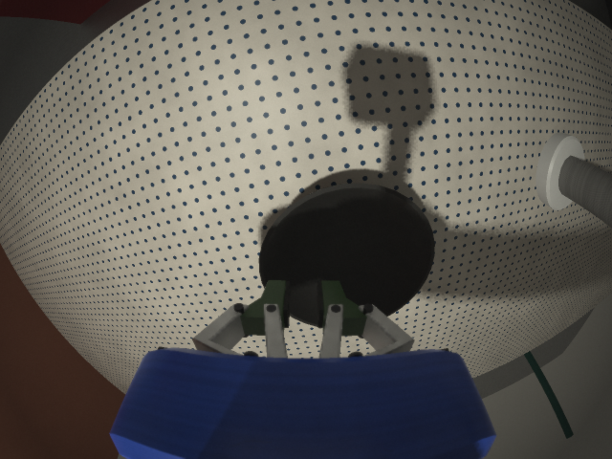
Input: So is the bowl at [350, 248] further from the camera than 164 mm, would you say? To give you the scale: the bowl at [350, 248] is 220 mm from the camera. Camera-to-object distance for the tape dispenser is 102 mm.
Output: Yes
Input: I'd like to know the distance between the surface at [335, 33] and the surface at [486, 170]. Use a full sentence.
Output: In the real scene, the surface at [335, 33] and the surface at [486, 170] are separated by 178 mm, point to point.
